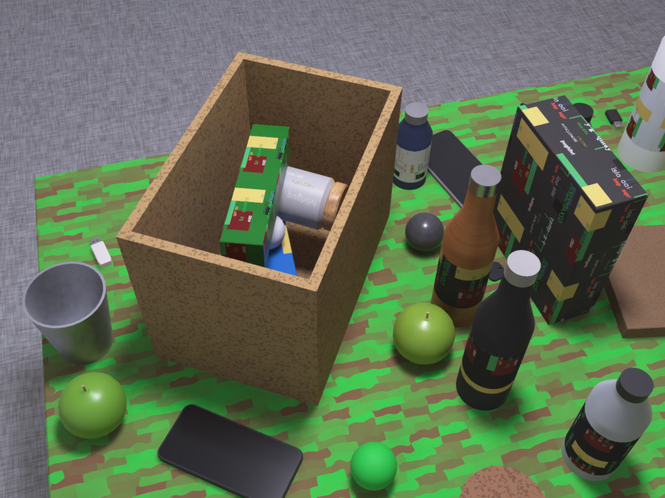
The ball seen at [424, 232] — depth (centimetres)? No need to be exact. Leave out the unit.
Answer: 95
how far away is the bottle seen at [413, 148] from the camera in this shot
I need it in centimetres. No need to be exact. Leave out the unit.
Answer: 100
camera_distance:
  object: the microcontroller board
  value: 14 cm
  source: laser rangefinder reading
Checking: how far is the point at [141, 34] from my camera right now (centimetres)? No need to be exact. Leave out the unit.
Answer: 237
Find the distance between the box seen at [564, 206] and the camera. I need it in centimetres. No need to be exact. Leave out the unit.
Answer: 81
